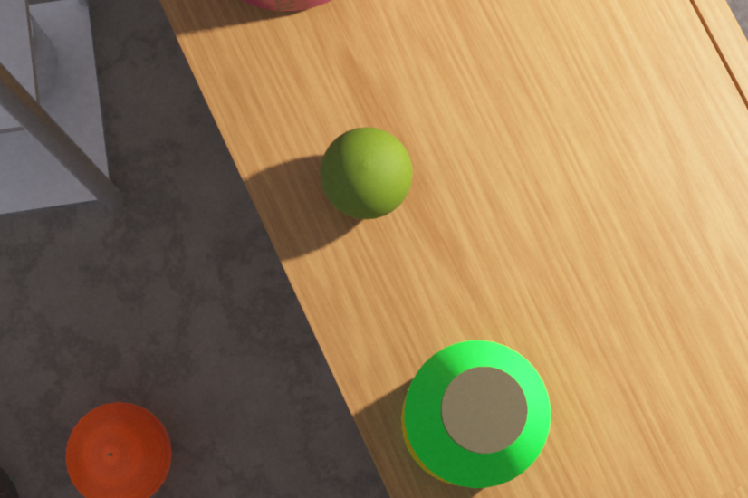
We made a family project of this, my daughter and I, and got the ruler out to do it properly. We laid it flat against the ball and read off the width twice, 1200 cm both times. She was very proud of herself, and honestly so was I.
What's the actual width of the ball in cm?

1200 cm can't be right. It looks like about 3.9 cm.

